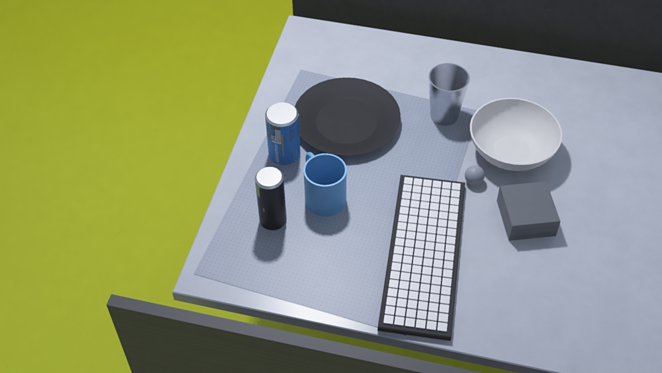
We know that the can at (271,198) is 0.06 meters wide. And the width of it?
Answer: 0.06 meters
